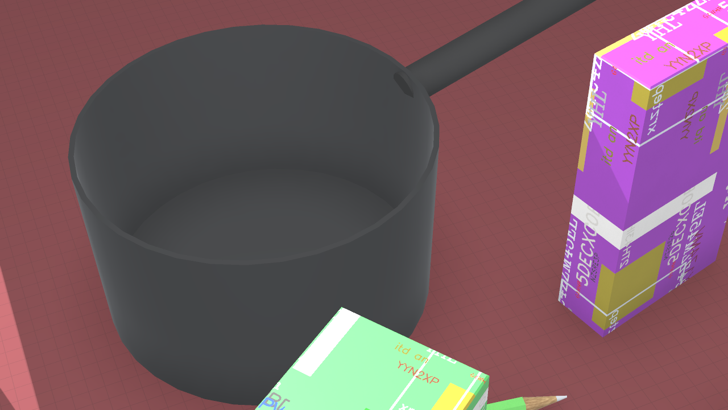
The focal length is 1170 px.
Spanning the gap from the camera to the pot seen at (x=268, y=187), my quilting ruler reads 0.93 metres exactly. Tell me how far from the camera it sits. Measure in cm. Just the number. 93
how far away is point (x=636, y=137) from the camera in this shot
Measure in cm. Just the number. 69.7
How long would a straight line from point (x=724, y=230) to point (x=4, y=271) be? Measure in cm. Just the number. 54.4
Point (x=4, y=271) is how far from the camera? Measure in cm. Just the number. 87.5
